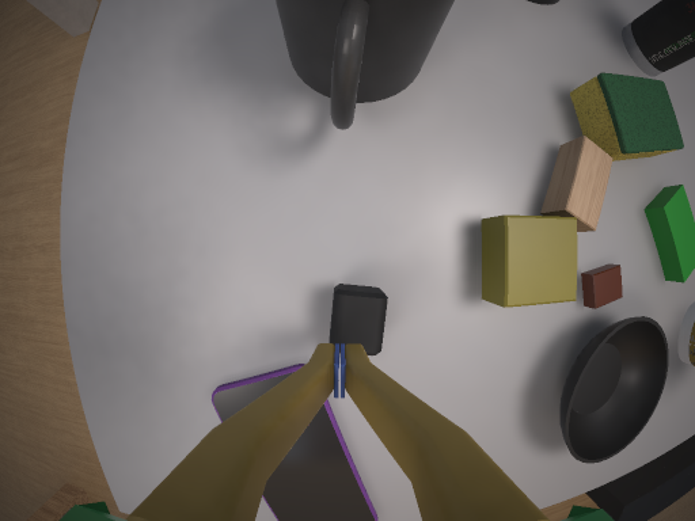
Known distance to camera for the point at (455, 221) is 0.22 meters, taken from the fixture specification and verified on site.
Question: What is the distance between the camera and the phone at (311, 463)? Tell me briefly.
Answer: Depth: 0.22 meters.

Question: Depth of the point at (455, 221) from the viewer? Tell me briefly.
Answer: You said it's 0.22 meters.

